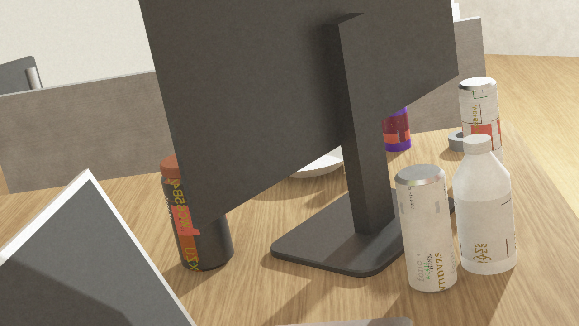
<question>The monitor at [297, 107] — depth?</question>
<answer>The monitor at [297, 107] sits about 892 mm away.</answer>
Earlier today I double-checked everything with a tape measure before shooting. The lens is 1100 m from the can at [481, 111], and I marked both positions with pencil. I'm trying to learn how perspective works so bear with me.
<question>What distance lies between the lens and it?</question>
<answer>I think there's been a mix-up: it looks like 1082 mm, not 1100 m.</answer>
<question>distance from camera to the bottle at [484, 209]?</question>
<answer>Roughly 835 mm from the viewpoint.</answer>
